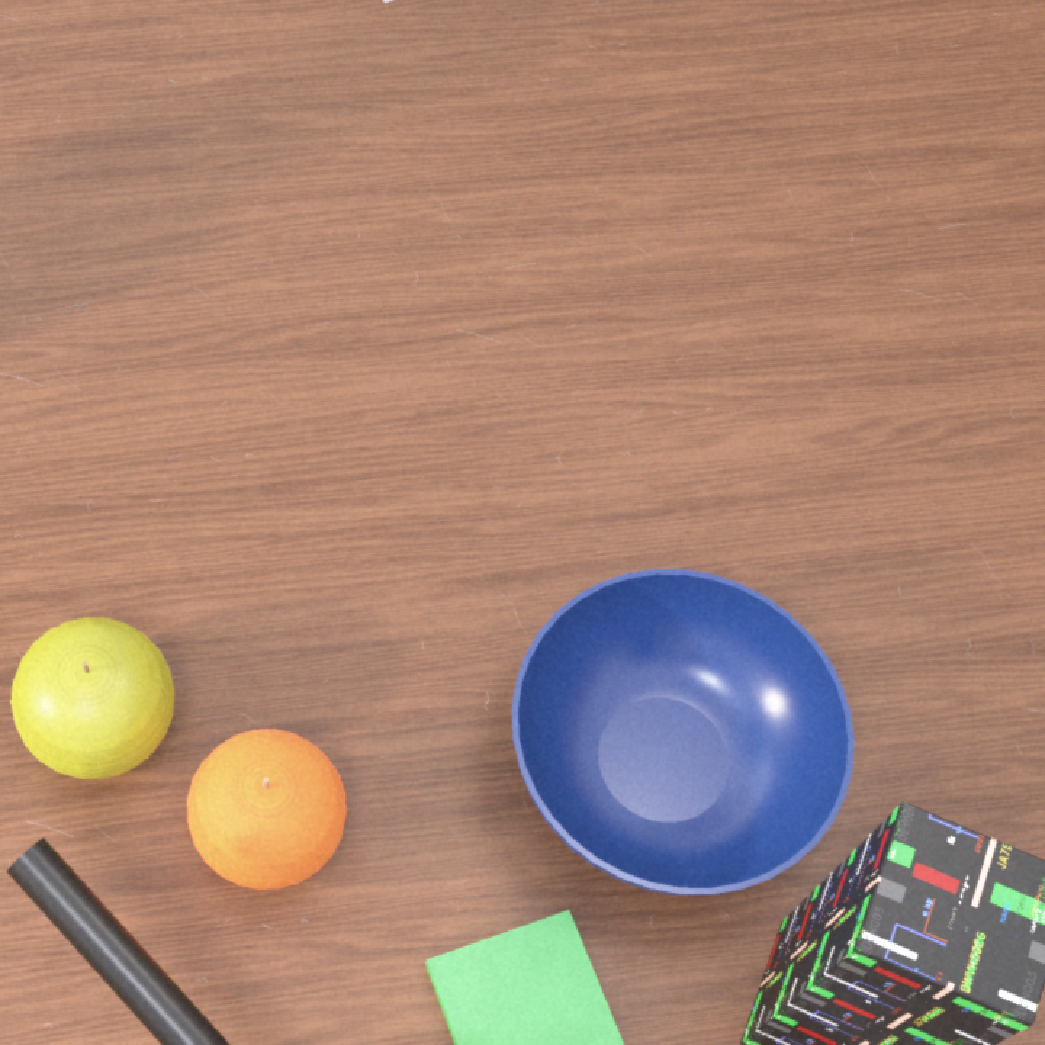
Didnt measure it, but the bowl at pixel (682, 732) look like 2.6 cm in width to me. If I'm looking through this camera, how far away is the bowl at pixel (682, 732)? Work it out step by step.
Real size: about 16.9 cm
Opposite edges: (513, 732), (852, 732)
Apparent size = 852 - 513 = 339 px
Focal length: about 1880 px
Depth = focal length * real size / apparent size = 1880 * 16.9 / 339 = 93.7 cm
